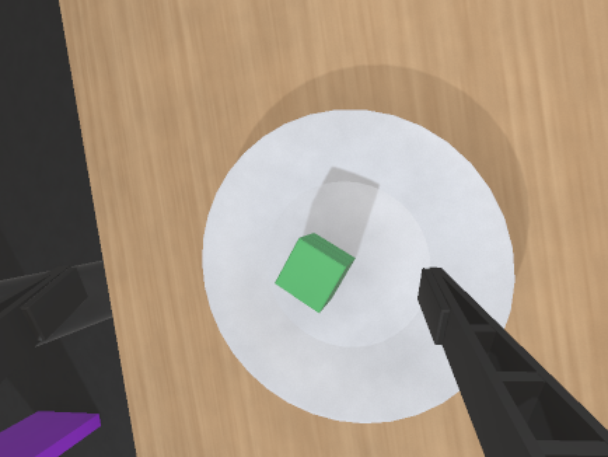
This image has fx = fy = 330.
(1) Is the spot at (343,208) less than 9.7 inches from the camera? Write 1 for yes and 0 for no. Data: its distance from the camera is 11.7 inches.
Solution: 0
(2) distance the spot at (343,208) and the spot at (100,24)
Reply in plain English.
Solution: Straight line: 13.5 inches.
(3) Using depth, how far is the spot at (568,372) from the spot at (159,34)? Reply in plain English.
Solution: I get 19.2 inches.
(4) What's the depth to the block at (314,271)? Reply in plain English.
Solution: 10.4 inches from the camera.
